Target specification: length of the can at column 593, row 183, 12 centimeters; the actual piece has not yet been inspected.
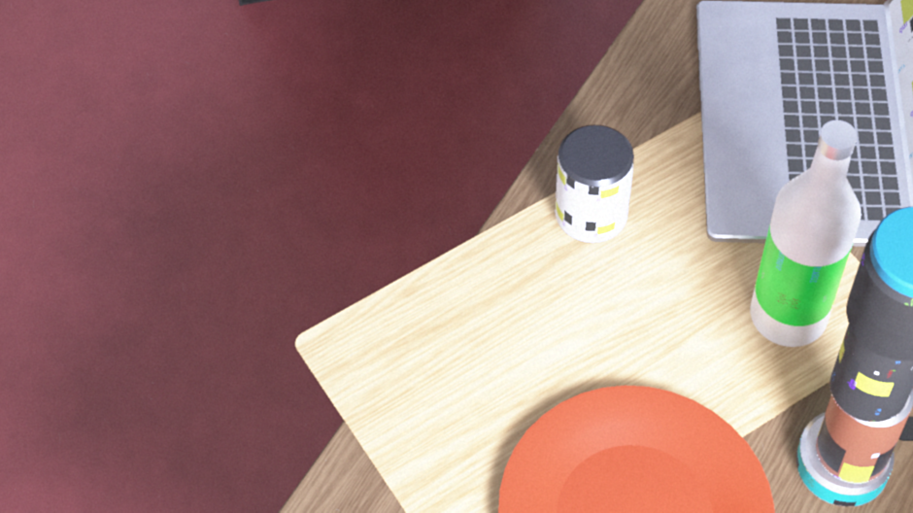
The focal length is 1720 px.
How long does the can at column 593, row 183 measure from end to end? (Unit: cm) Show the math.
Depth: about 171.4 cm
Edges: (588, 242), (599, 124)
Size in the image = sqrt((599 - 588)^2 + (242 - 124)^2) = 119 px
Physical size = depth * size in the image / focal length = 171.4 * 119 / 1720 = 11.9 cm
